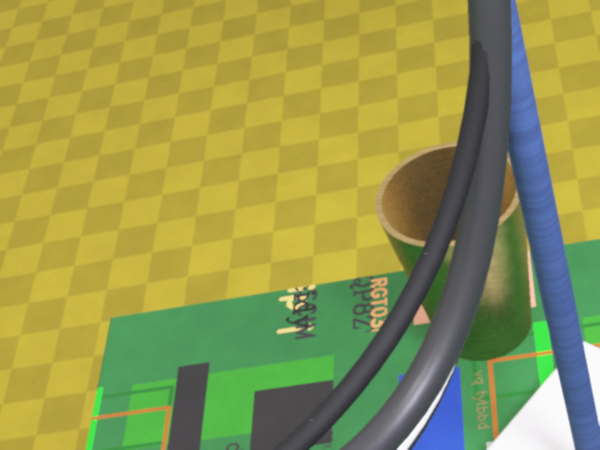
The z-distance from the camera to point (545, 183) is 44 centimeters.
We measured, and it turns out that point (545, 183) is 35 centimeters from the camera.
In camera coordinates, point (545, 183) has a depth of 35 centimeters.
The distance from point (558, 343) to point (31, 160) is 131 centimeters.
